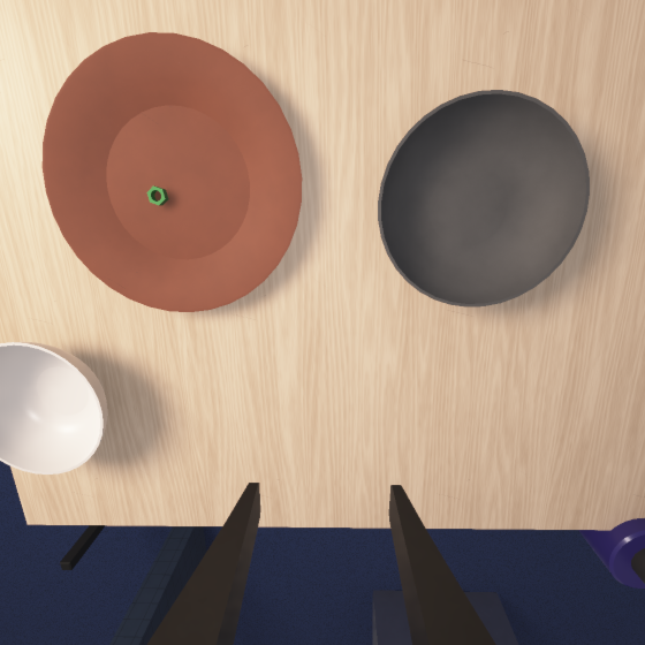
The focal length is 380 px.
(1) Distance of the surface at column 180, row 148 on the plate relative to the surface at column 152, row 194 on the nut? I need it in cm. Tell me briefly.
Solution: Somewhere around 5cm.
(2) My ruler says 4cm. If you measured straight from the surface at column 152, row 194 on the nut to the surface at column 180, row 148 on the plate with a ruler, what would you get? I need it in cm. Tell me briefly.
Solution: 4cm, going by the figure you gave.
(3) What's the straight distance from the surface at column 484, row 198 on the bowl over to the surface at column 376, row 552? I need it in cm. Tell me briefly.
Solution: I get 129cm.
